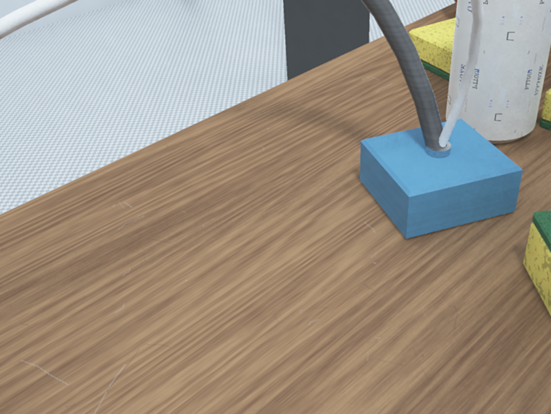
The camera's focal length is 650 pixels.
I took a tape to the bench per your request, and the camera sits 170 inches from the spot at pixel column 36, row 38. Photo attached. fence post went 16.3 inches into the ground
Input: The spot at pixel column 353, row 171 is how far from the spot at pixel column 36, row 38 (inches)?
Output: 165.9 inches
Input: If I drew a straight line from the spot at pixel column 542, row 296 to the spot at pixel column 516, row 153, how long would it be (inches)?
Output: 7.9 inches
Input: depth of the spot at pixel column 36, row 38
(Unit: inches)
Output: 170 inches
